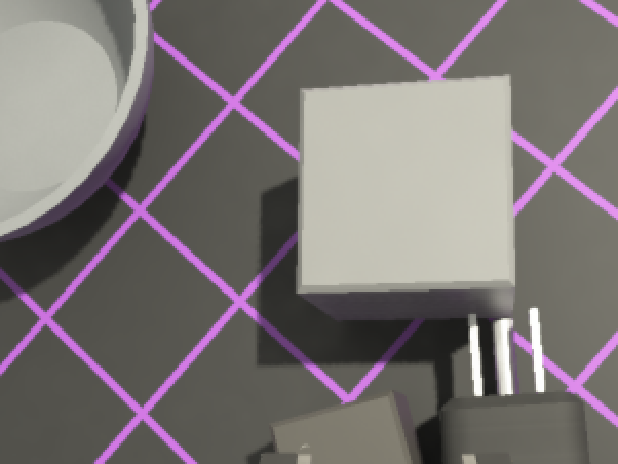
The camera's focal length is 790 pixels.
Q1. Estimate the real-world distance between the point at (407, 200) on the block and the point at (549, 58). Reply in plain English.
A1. The straight-line distance between the point at (407, 200) on the block and the point at (549, 58) is 70mm.

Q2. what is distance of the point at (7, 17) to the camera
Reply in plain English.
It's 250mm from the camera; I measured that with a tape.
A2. The depth of the point at (7, 17) is 250mm.

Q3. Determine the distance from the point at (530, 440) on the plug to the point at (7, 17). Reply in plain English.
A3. The Euclidean distance from the point at (530, 440) on the plug to the point at (7, 17) measures 195mm.

